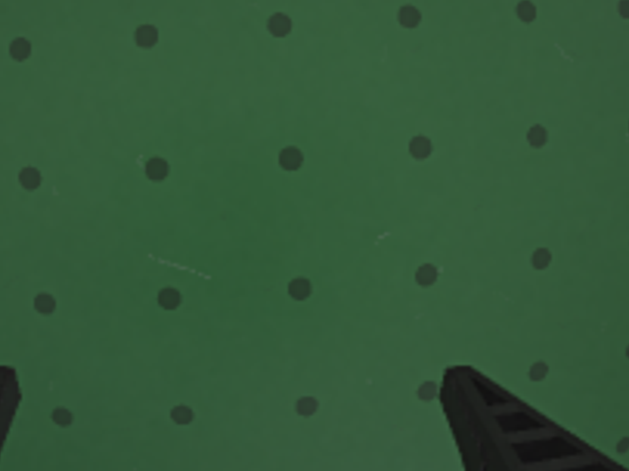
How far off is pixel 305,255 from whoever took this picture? 22.5 centimetres.
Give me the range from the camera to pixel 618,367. 25 centimetres.
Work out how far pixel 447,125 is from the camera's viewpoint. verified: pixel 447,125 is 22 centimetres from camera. 22 centimetres.
